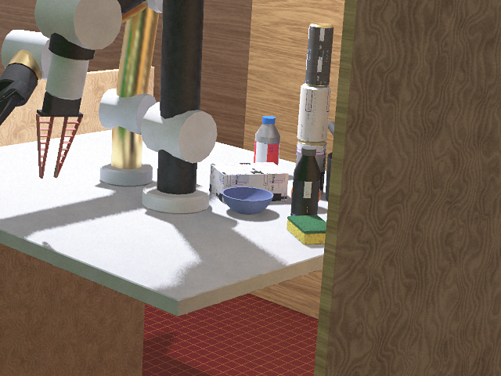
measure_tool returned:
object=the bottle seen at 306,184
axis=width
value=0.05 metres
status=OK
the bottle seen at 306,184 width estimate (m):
0.05
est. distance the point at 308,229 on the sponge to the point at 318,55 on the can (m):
0.42
